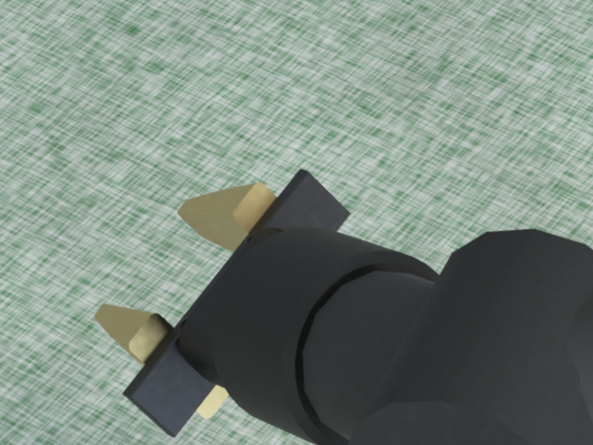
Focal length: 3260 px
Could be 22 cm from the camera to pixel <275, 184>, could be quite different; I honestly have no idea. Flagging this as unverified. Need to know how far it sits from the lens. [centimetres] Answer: 166.8 cm
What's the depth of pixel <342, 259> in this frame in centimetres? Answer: 96.2 cm
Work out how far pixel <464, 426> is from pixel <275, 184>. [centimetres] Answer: 80.8 cm
